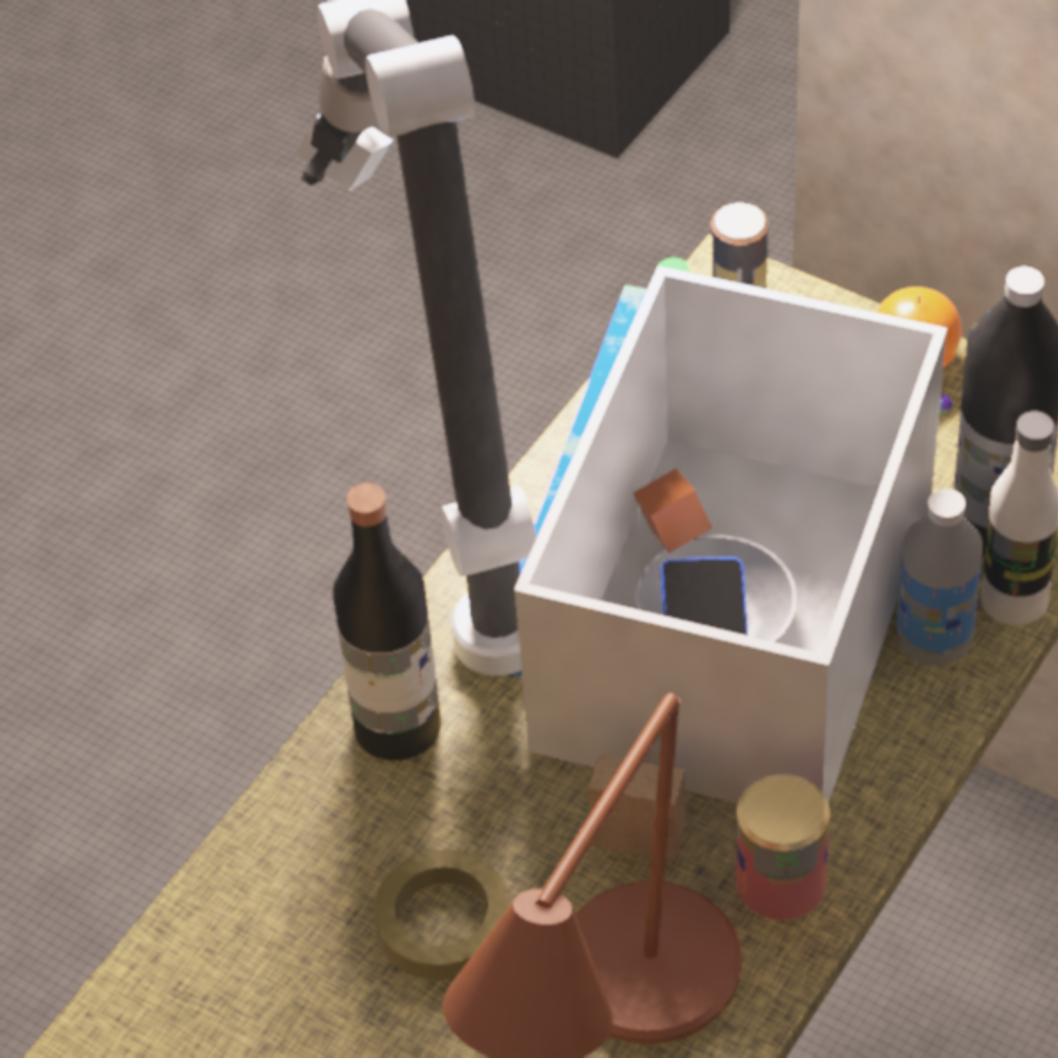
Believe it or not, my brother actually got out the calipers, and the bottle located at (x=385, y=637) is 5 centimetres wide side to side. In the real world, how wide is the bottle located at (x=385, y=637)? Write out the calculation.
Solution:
Physical size ≈ 5.0 cm (given)
So the width is 5.0 cm.
